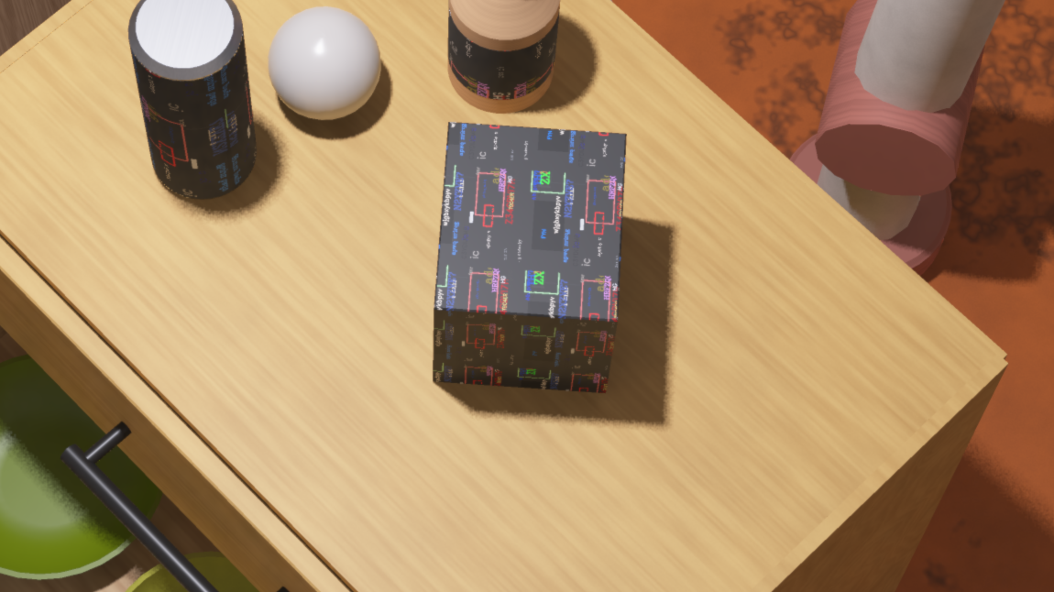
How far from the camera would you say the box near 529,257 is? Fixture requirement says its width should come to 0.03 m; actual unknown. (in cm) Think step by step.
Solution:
Actual size ≈ 8.4 cm
Edge pixels: (438, 251), (619, 263)
Size in the image = √((619 − 438)² + (263 − 251)²) = 181 px
Focal length ≈ 2840 px
Depth = focal length × actual size ÷ size in the image = 2840 × 8.4 ÷ 181 = 131.8 cm
